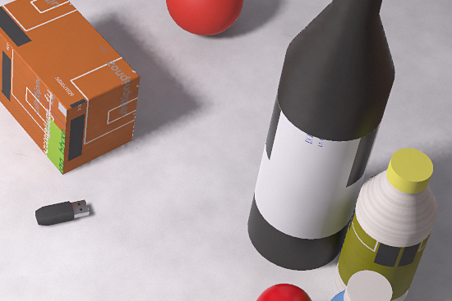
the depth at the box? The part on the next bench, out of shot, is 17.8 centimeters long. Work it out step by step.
Real span ≈ 14.5 cm
Edge pixels: (0, 6), (119, 146)
Span in the image = √((119 − 0)² + (146 − 6)²) = 184 px
Focal length ≈ 1320 px
Depth = focal length × real span ÷ span in the image = 1320 × 14.5 ÷ 184 = 104.0 cm
